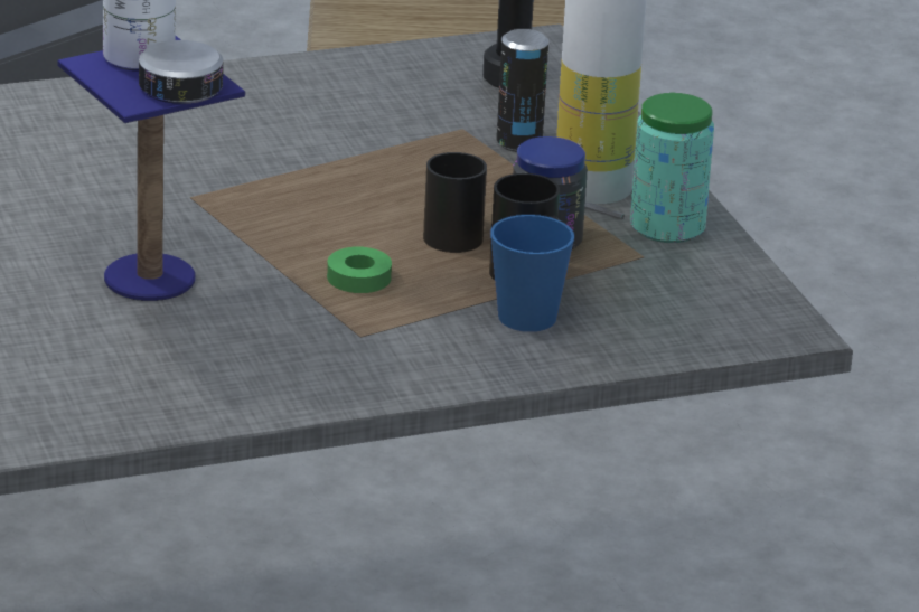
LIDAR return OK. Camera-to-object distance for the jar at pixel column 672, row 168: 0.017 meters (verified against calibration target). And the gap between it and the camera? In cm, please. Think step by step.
0.017 meters can't be right, so I'll go by the picture.
Physical span ~ 8.0 cm
Opposite edges: (635, 164), (710, 170)
Span in pixels = sqrt((710 - 635)**2 + (170 - 164)**2) = 75 px
Focal length ~ 3470 px
Distance from the camera = focal length * physical span / span in pixels = 3470 * 8.0 / 75 = 370.1 cm
